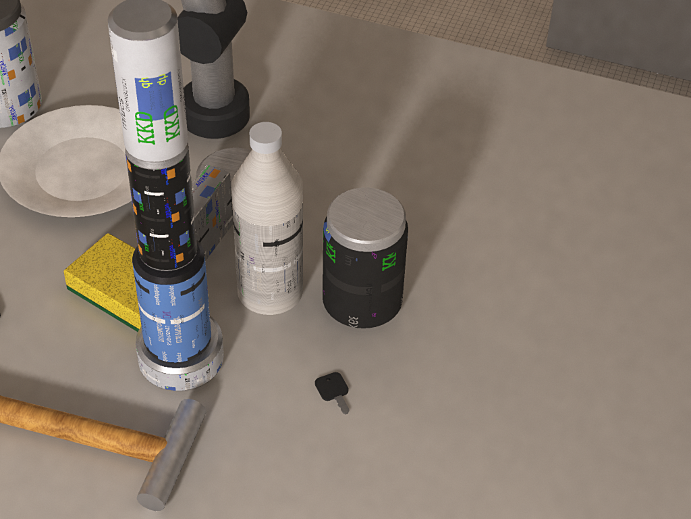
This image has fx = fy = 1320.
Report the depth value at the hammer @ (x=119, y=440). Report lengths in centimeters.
123cm
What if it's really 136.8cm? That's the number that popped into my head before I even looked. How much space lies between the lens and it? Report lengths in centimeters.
123cm
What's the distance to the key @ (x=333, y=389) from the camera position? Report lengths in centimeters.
130.1cm
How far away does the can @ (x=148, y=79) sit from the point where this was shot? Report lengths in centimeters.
102.6cm
